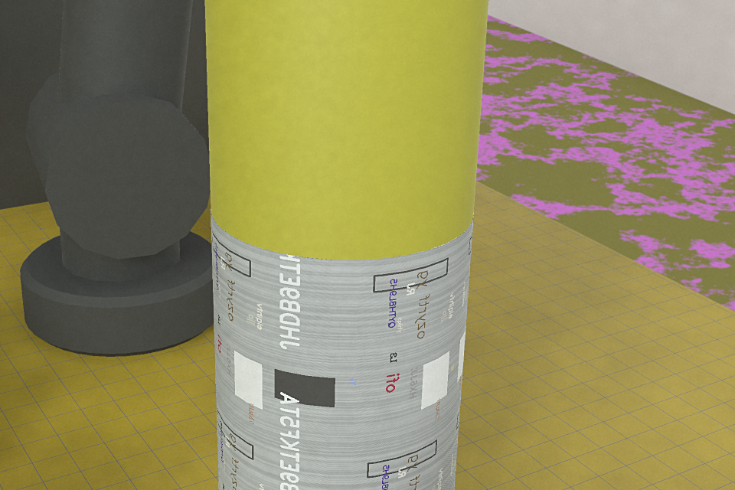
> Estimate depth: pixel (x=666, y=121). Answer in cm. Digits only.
357.2
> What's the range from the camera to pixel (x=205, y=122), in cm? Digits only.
84
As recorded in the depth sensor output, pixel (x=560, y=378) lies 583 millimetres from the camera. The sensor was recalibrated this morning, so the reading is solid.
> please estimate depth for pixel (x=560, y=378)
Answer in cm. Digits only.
58.3
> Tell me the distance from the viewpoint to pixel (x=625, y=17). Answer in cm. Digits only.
412.9
